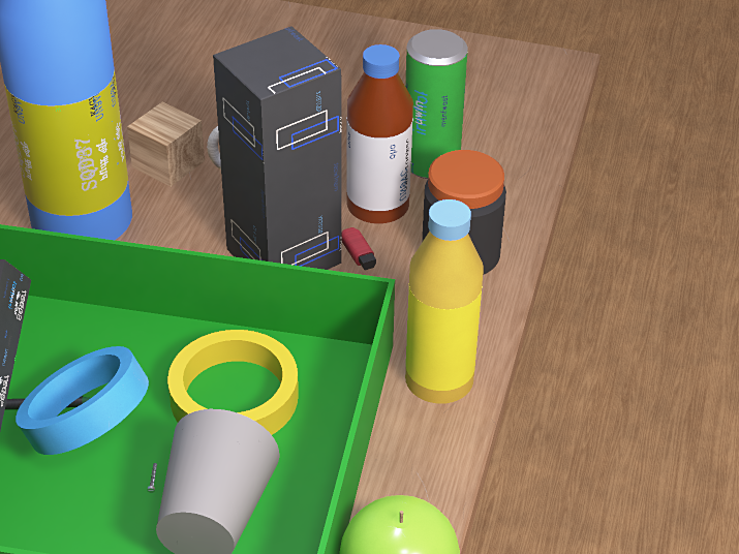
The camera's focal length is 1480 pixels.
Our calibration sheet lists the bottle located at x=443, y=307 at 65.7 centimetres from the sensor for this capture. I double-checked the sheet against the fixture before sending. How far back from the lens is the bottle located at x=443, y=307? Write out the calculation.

Distance from the camera ≈ 65.7 cm (from the question)
So the depth is 65.7 cm.
